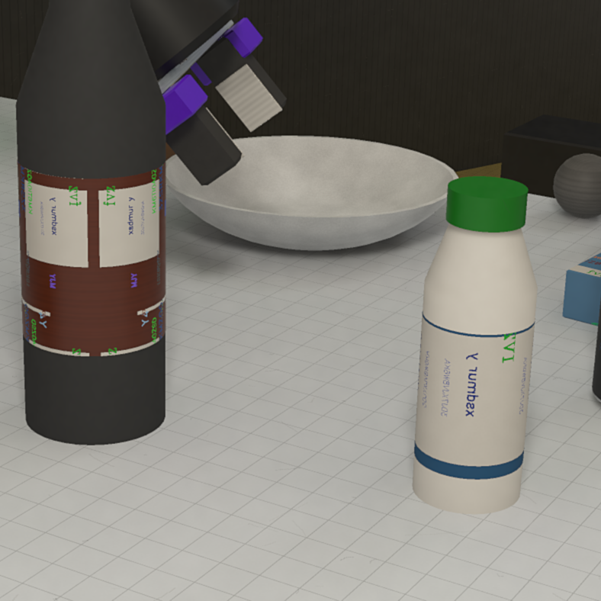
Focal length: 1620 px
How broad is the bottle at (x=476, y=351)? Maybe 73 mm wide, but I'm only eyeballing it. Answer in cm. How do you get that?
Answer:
Distance ≈ 61.7 cm
Edge pixels: (420, 341), (532, 348)
Span in pixels = √((532 - 420)² + (348 - 341)²) = 112 px
Real span = distance · span in pixels / focal length = 61.7 · 112 / 1620 = 4.3 cm
